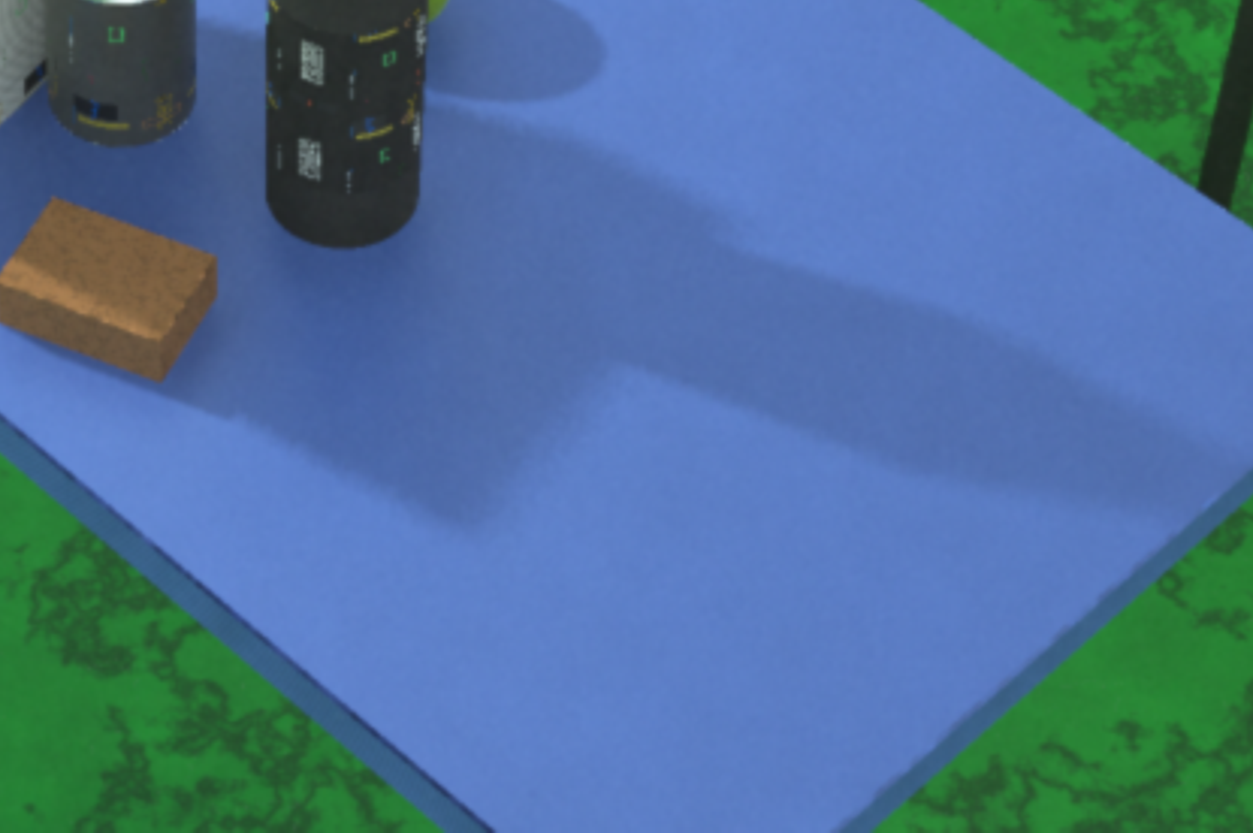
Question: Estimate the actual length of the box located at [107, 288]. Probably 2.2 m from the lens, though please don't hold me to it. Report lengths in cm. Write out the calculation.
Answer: Depth ≈ 216.1 cm
Endpoints: (12, 253), (199, 323)
Size in pixels = √((199 − 12)² + (323 − 253)²) = 200 px
Focal length ≈ 4560 px
True size = depth × size in pixels ÷ focal length = 216.1 × 200 ÷ 4560 = 9.5 cm
